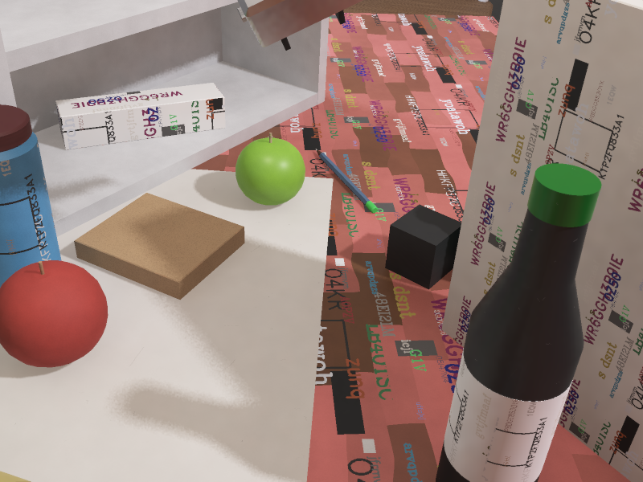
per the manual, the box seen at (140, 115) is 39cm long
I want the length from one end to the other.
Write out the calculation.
Physical span ≈ 39.0 cm (given)
There's nothing to calculate: the length is 39.0 cm.
